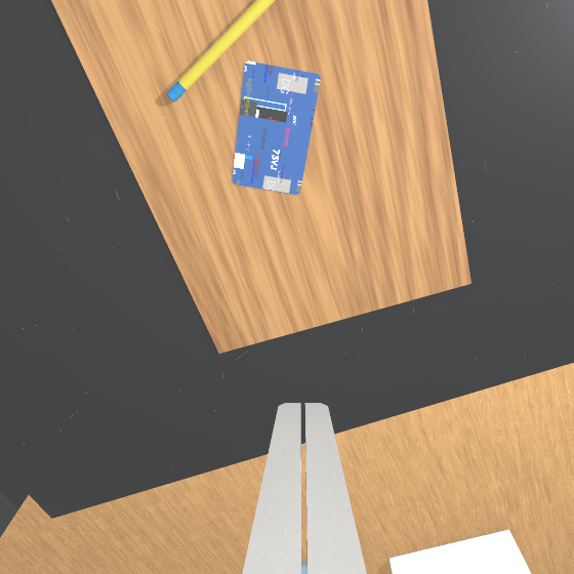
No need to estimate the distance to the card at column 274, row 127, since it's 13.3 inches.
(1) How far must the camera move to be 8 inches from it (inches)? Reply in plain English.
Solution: That would be 5.3 inches.
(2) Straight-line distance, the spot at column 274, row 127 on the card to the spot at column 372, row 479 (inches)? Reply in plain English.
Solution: Straight line: 70.8 inches.
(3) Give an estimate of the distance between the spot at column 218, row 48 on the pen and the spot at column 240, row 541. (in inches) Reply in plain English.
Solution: Straight line: 86.6 inches.
